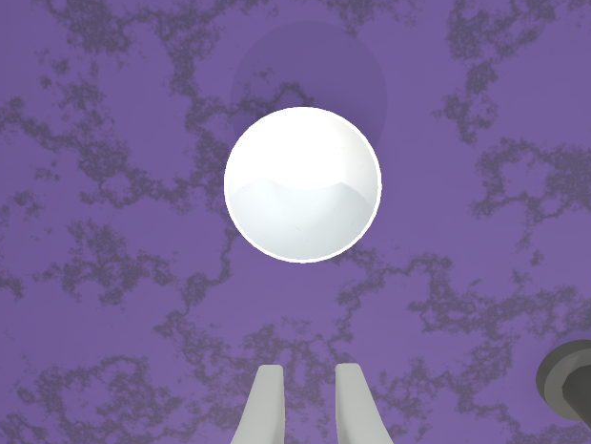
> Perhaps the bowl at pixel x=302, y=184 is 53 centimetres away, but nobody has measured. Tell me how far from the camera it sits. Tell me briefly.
Maybe 40.6 centimetres.
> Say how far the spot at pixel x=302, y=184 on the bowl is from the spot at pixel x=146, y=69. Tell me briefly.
About 17.9 centimetres.
